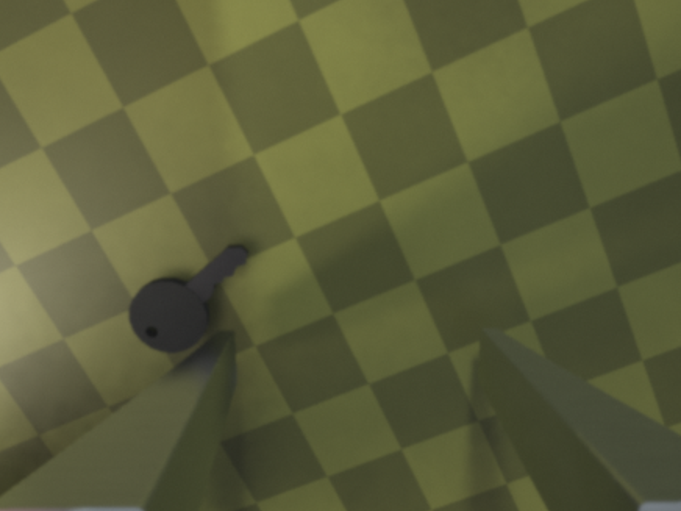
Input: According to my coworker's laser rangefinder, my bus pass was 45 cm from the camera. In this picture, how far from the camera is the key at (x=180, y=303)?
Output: 17.2 cm or so.
